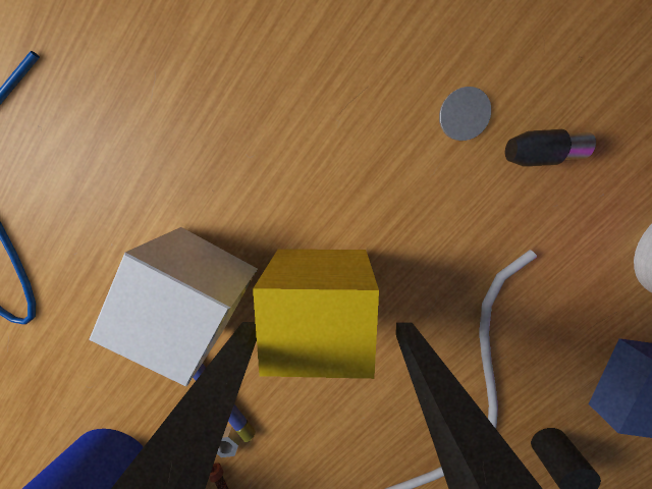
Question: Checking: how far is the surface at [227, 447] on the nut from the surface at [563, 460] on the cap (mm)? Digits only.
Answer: 205

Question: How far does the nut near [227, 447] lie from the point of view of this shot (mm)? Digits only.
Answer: 202

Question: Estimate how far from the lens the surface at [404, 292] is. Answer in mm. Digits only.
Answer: 171

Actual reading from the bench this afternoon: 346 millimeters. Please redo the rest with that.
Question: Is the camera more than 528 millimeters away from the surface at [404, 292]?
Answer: no

